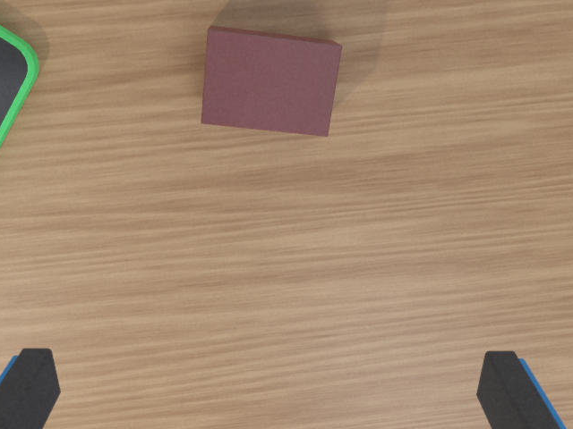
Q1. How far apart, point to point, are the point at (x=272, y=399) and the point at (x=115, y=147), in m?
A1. 0.153

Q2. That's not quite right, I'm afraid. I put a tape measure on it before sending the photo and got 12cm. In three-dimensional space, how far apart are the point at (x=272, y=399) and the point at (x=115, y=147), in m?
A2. 0.12

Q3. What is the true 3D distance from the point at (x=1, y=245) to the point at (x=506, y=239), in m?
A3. 0.182

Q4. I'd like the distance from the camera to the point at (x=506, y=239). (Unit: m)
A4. 0.202

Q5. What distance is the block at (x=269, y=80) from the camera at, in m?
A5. 0.155

